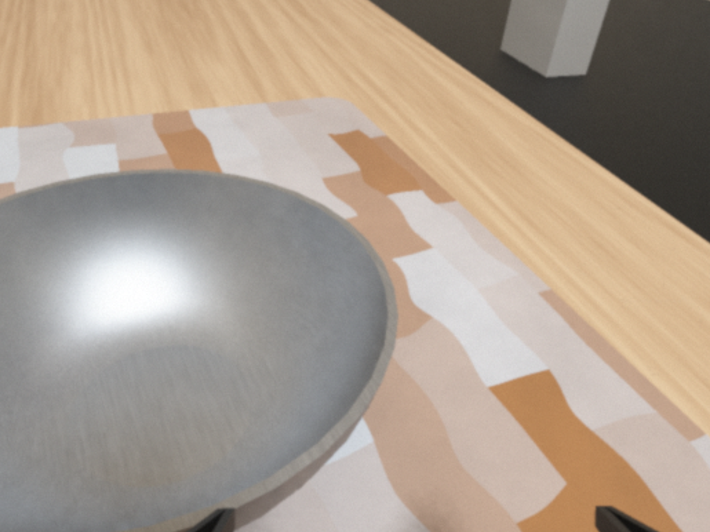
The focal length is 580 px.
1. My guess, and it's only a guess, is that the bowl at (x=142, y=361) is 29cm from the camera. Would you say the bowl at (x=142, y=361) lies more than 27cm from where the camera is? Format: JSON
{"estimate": false}
